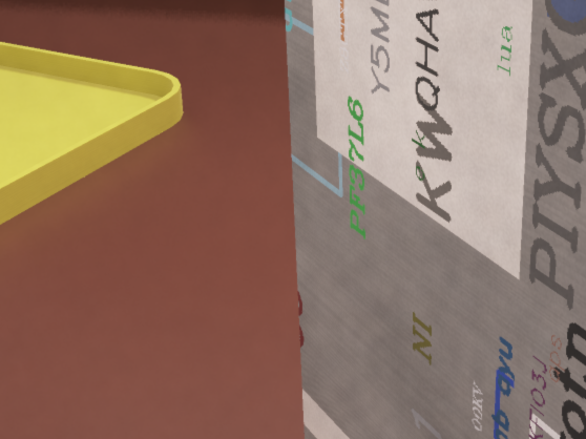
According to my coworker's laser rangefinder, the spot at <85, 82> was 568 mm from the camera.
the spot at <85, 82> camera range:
568 mm
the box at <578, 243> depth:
176 mm
